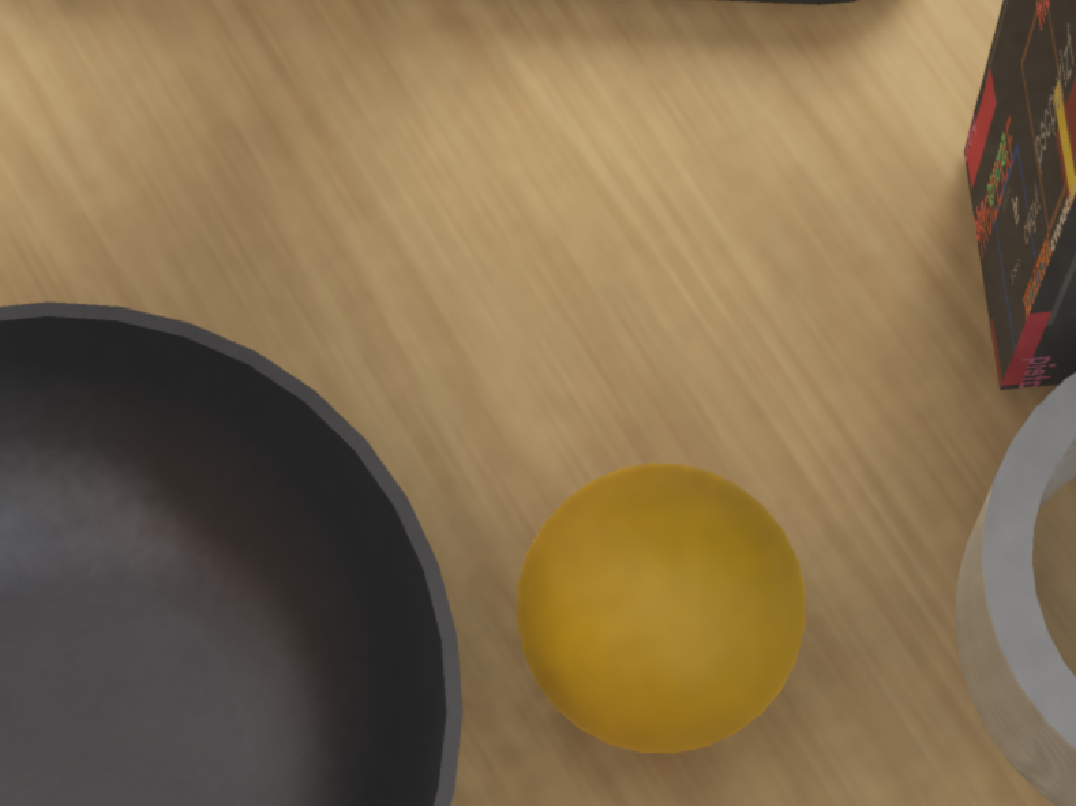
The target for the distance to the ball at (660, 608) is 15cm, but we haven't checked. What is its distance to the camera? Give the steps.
Real size ≈ 5.5 cm
Edges: (517, 608), (803, 608)
Size in the image = 803 - 517 = 286 px
Focal length ≈ 2310 px
Depth = focal length * real size / size in the image = 2310 * 5.5 / 286 = 44.4 cm
